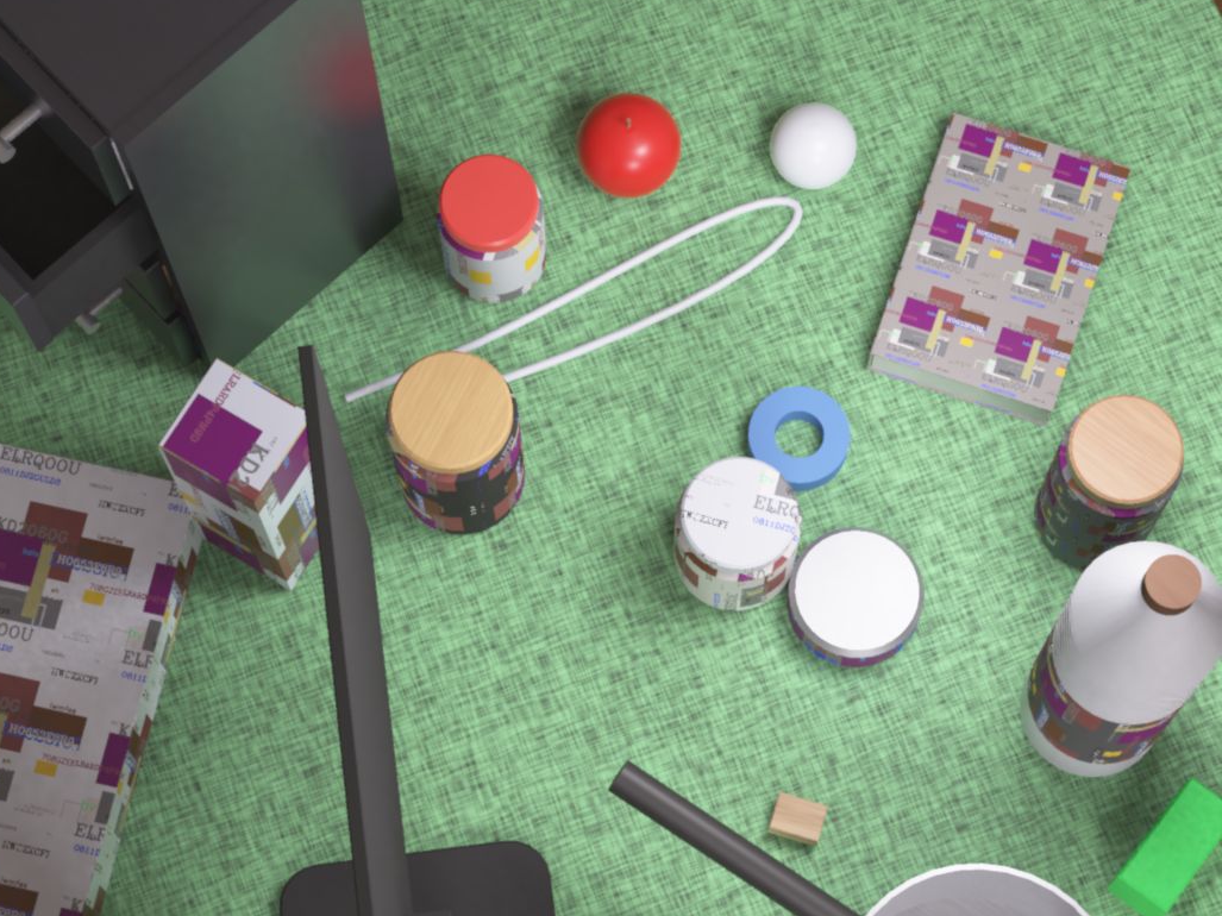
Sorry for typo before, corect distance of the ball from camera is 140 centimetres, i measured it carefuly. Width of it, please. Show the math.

Depth = 140.0 cm (from the question)
Edges: (770, 145), (856, 145)
Size in the image = 856 − 770 = 86 px
Focal length ≈ 3070 px
Actual size = depth × size in the image / focal length = 140.0 × 86 / 3070 = 3.9 cm
